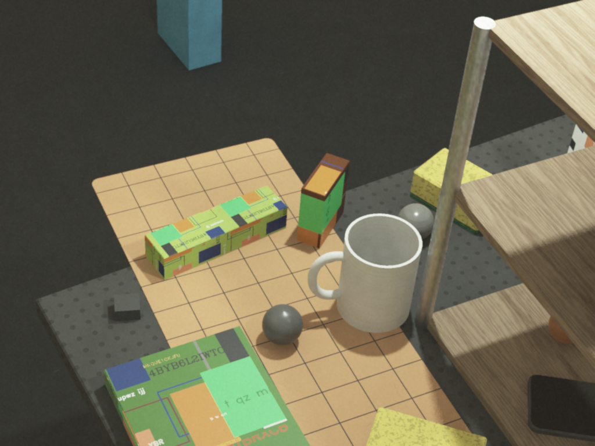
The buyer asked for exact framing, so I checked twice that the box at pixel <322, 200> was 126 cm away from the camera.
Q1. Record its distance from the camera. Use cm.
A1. The answer is 126 cm.

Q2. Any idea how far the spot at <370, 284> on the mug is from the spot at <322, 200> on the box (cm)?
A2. It comes to 13 cm.

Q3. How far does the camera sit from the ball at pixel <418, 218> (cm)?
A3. The depth is 130 cm.

